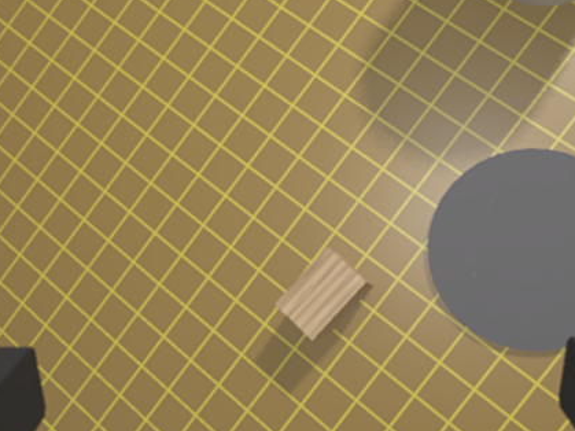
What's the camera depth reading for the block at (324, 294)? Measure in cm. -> 26 cm
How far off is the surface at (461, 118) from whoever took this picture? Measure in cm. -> 30 cm
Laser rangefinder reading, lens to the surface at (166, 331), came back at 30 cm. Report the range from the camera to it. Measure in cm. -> 30 cm
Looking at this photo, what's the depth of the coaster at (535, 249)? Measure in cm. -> 26 cm
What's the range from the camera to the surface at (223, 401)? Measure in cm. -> 29 cm
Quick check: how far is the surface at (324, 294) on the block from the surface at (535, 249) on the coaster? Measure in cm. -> 10 cm
